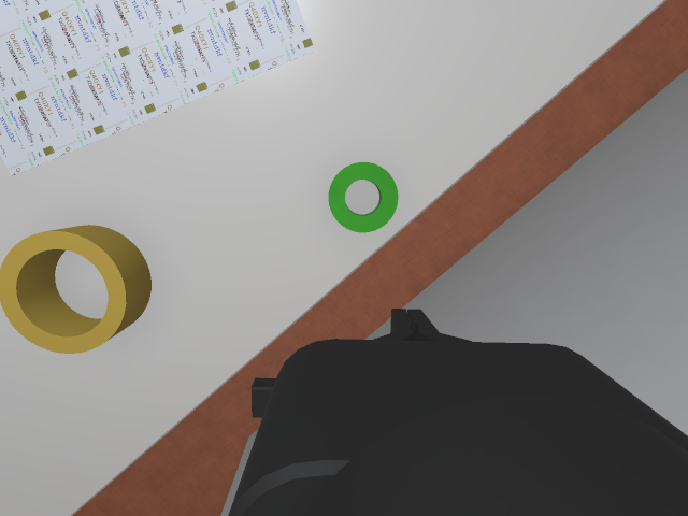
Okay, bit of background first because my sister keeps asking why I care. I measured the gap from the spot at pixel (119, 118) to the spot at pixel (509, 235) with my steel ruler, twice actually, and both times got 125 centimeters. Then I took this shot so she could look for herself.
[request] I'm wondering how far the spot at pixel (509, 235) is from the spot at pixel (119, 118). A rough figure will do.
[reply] 125 centimeters
